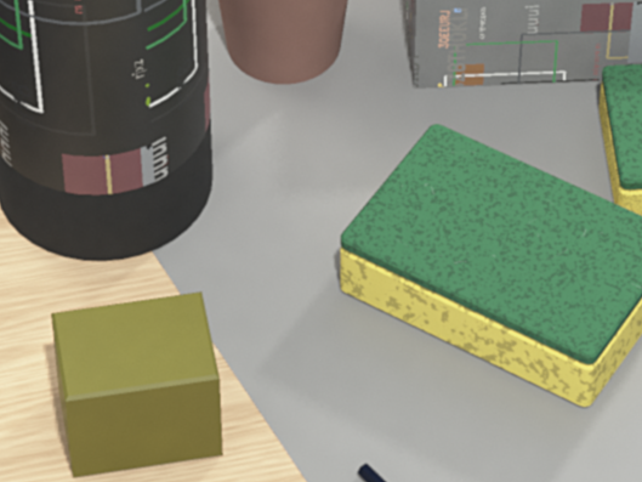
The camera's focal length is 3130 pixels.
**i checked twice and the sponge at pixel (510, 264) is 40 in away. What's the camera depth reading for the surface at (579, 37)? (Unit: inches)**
~42.9 in

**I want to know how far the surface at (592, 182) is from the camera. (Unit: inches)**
~42.4 in

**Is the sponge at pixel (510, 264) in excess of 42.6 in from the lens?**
No

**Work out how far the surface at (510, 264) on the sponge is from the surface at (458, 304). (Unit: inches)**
~0.9 in

